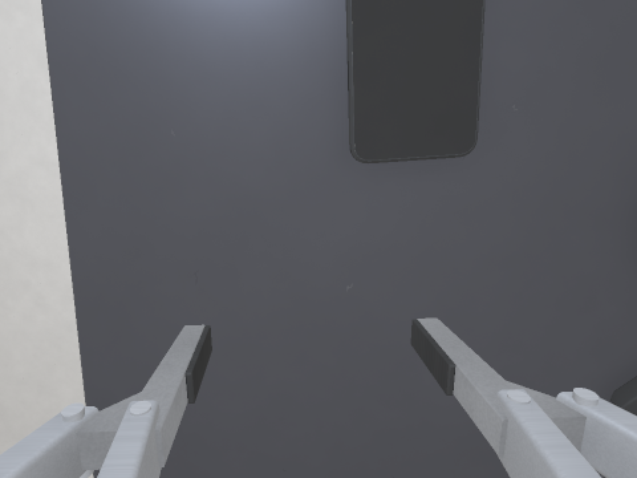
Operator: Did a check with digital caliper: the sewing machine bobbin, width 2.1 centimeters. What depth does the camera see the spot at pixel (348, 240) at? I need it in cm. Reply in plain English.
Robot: It's 24 centimeters away.
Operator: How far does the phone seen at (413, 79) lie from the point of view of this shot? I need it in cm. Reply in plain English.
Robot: 21.2 centimeters from the camera.
